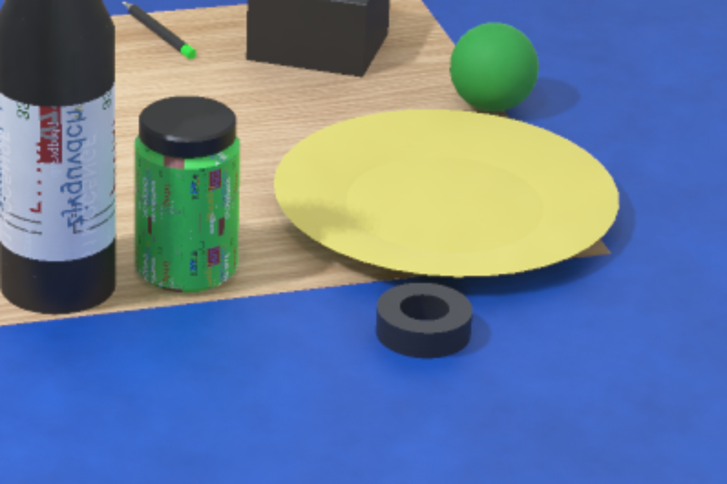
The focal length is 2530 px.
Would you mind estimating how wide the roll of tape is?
0.06 meters.
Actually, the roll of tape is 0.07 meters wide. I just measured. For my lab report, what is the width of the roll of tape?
0.07 meters.
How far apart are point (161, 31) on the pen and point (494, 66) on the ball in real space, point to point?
0.34 meters.
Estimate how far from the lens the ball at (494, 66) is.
2.21 meters.
